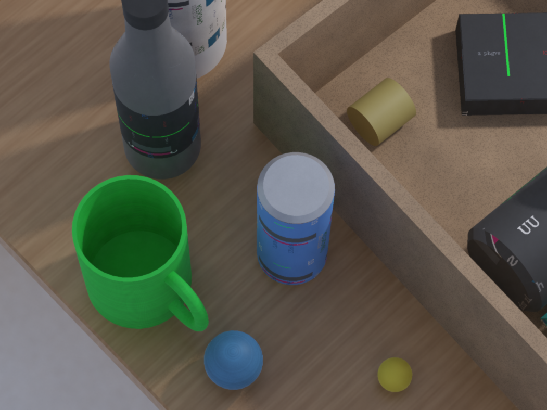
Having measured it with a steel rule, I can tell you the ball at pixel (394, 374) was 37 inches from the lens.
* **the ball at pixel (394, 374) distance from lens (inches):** 37
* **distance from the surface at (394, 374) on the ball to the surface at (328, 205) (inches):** 5
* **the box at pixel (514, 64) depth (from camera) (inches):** 40
